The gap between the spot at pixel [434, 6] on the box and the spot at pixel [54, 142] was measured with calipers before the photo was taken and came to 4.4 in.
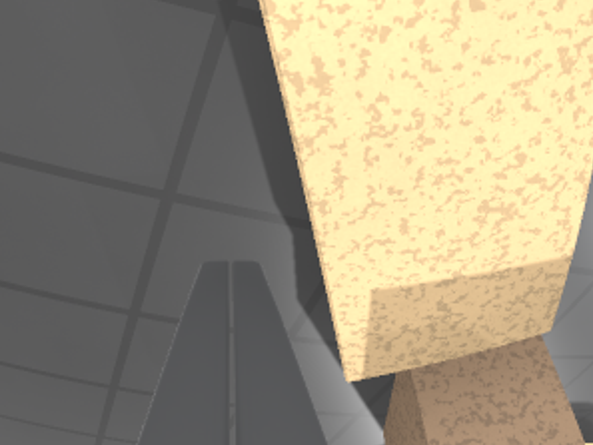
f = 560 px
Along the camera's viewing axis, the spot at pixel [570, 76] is 4.5 in out.
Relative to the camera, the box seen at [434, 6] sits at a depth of 3.9 in.
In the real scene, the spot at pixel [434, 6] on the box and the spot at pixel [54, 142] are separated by 4.4 in, point to point.
